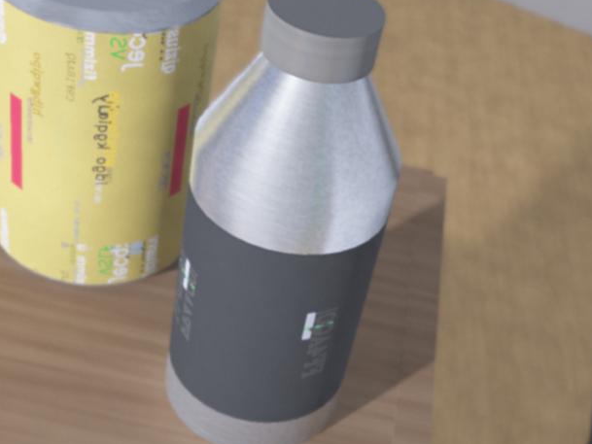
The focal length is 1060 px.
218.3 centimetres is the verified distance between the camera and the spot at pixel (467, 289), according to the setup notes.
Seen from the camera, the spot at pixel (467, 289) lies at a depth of 218.3 centimetres.
